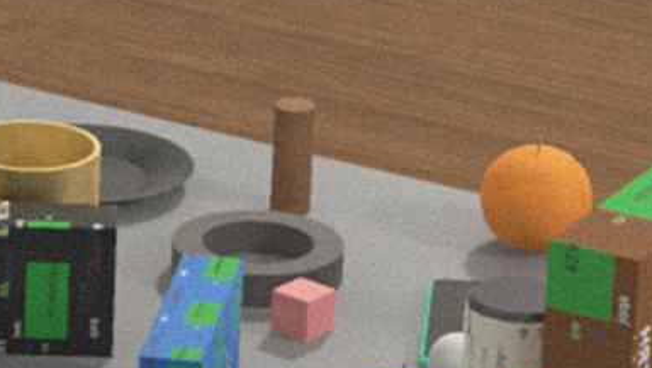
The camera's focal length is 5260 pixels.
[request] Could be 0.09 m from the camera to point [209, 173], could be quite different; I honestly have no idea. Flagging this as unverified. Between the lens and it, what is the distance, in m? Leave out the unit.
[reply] 3.7
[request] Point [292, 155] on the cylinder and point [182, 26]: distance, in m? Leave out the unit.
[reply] 2.76
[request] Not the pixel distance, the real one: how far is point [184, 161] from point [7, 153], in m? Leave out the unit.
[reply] 0.22
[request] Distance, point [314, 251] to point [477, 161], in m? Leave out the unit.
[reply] 2.49
